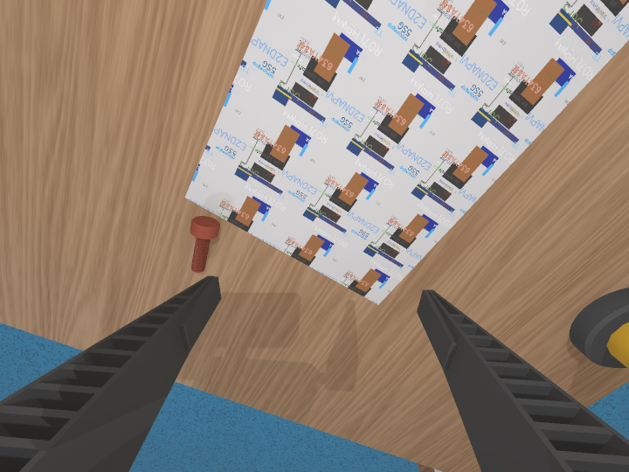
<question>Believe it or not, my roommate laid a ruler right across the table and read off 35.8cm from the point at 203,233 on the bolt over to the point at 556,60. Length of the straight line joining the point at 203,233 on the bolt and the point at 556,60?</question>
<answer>35.8cm</answer>
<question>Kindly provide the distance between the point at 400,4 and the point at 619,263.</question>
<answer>About 37.3cm</answer>
